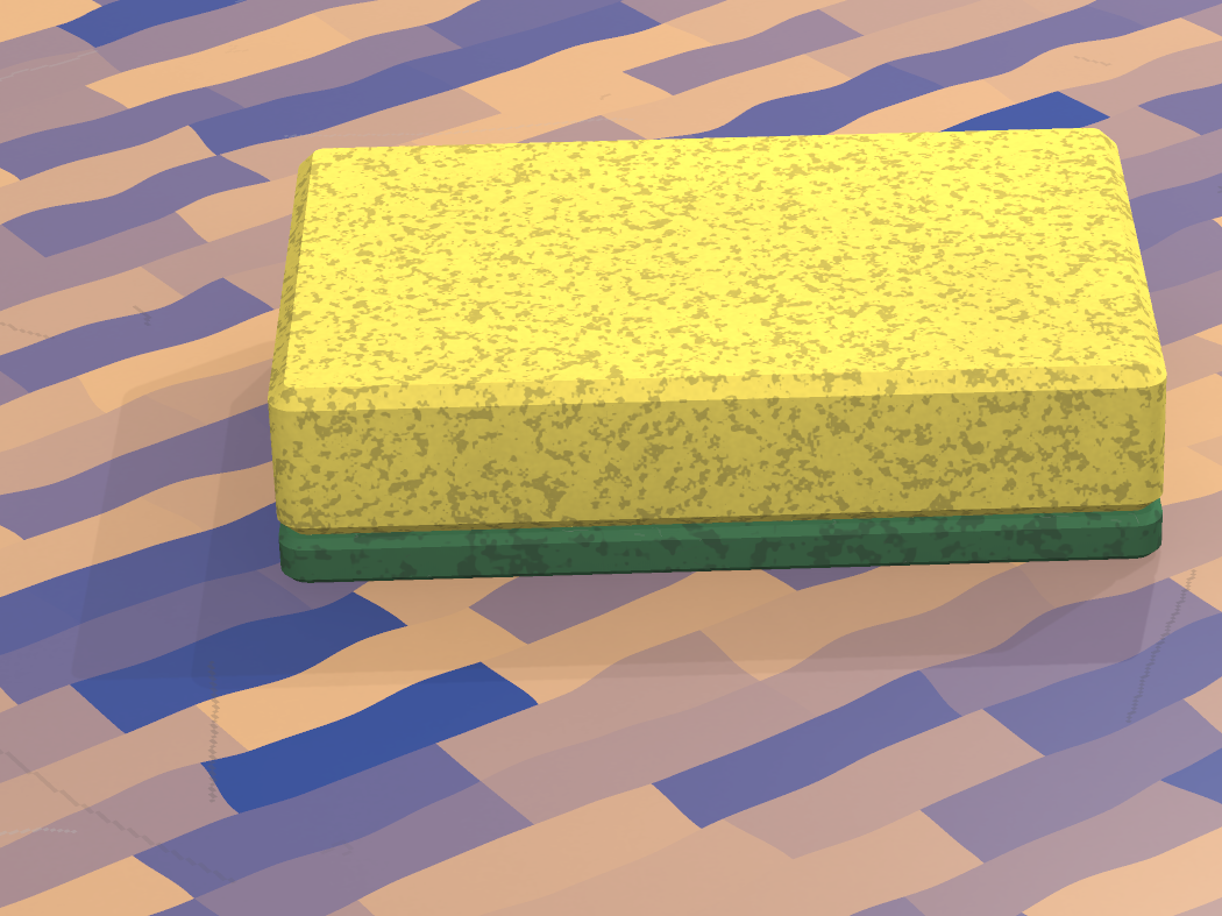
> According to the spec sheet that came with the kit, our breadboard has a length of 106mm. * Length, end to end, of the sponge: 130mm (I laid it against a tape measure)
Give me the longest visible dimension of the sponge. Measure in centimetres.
13
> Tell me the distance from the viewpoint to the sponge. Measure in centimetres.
68
